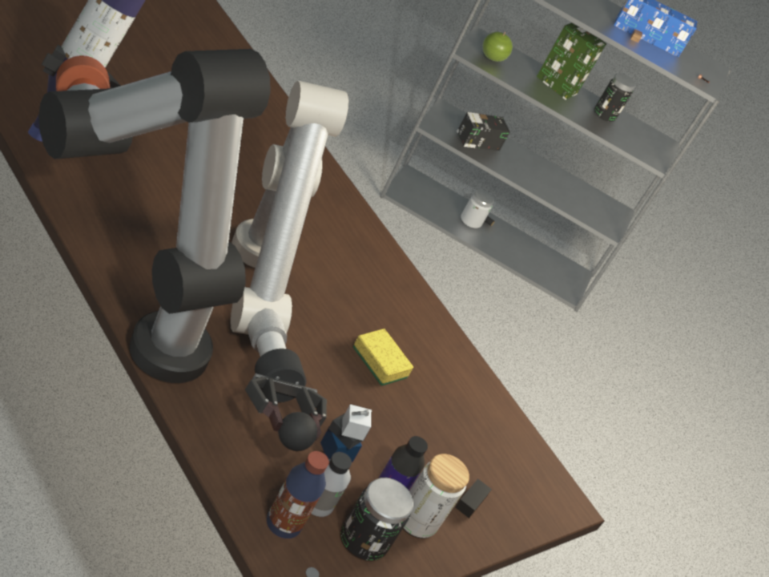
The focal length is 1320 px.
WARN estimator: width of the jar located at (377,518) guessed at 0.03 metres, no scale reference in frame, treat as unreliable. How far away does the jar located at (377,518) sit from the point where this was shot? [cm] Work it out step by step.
Physical size ≈ 7.6 cm
Endpoints: (354, 505), (400, 532)
Size in the image = √((400 - 354)² + (532 - 505)²) = 53 px
Distance = focal length × physical size / size in the image = 1320 × 7.6 / 53 = 189.3 cm
